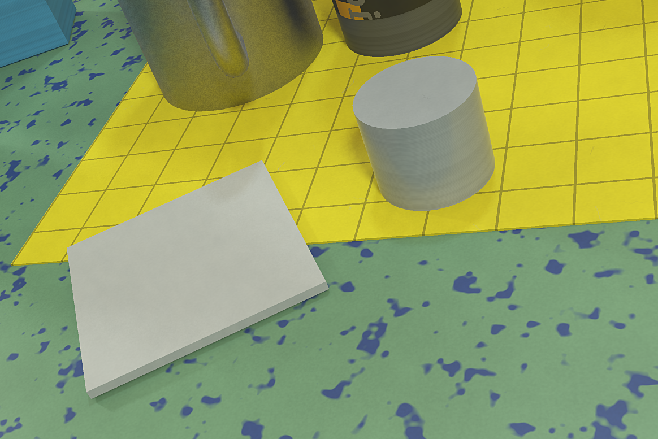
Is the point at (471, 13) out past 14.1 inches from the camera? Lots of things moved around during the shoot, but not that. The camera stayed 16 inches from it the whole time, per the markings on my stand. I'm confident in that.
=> yes
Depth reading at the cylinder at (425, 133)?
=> approx. 11.4 inches
